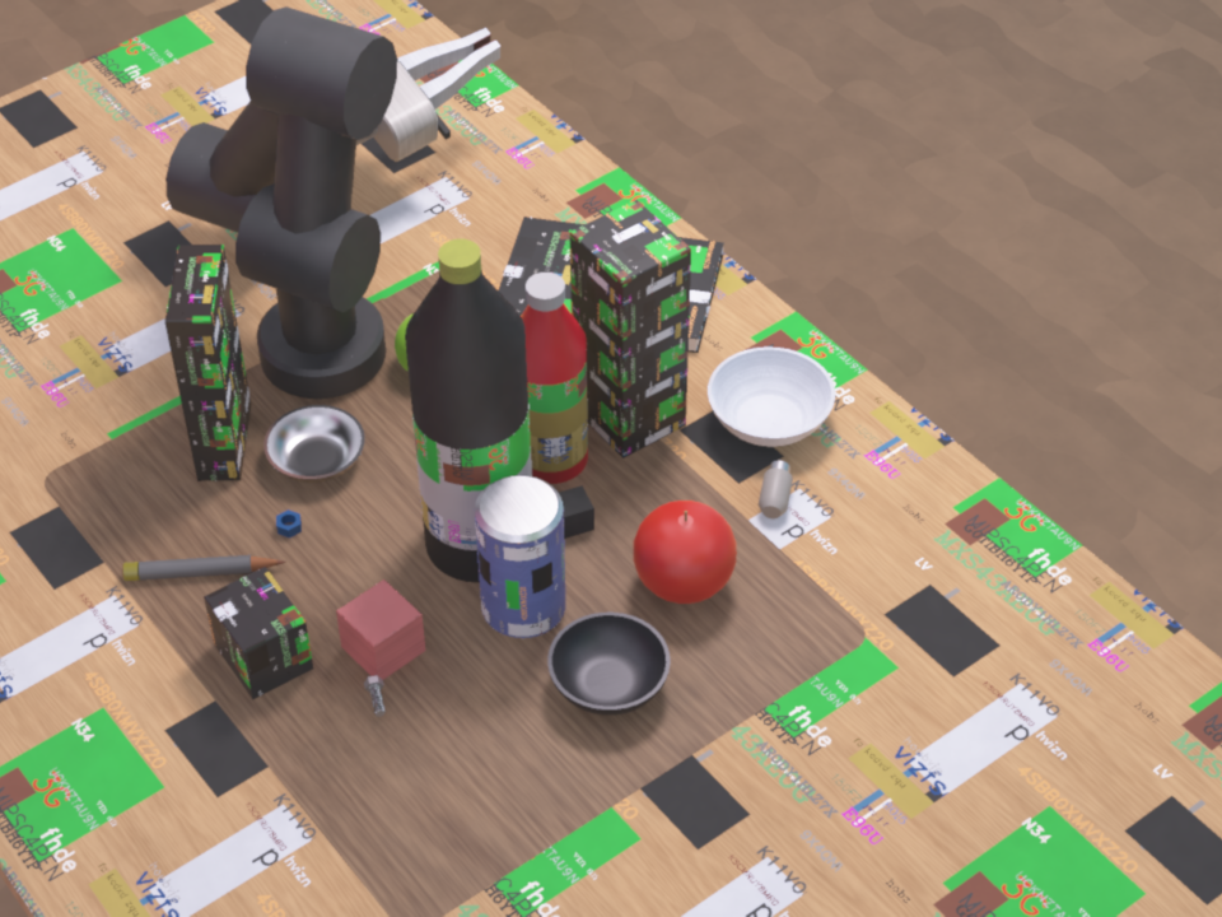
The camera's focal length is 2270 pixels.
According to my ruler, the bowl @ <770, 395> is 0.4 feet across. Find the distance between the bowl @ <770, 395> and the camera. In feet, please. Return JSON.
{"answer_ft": 7.4}
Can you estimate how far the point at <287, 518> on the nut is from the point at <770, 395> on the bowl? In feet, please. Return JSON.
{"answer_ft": 1.6}
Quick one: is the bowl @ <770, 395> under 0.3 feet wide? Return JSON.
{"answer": false}
